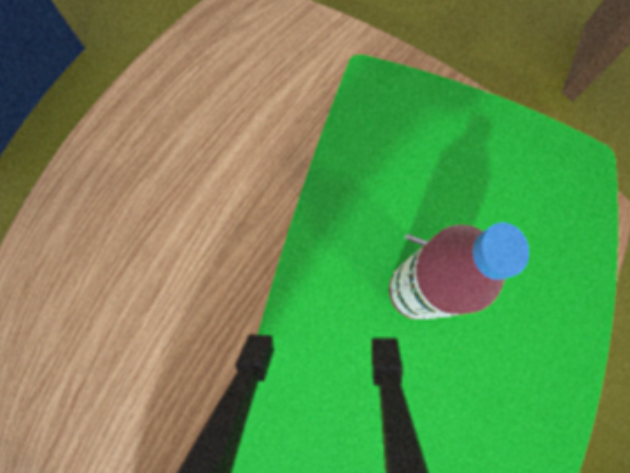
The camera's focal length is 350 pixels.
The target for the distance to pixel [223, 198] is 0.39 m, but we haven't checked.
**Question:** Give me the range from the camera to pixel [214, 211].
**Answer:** ~0.399 m

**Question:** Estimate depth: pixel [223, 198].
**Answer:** ~0.402 m

